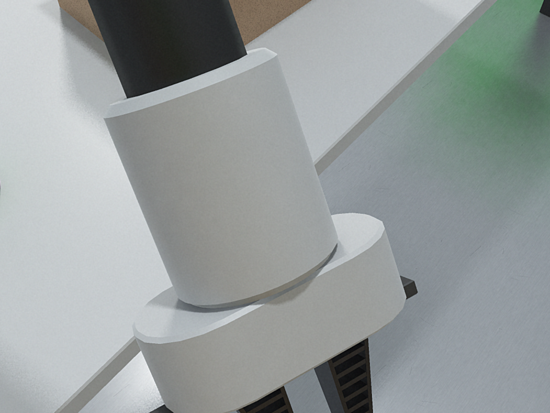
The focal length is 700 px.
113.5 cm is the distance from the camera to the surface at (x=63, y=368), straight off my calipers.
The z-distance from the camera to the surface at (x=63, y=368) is 113.5 cm.
